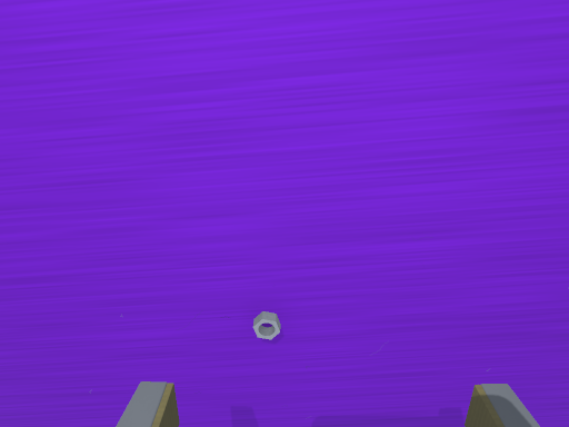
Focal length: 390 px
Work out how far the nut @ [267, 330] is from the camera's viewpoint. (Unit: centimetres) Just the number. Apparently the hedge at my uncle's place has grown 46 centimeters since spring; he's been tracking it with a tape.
16
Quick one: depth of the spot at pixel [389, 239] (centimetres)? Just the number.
14.4
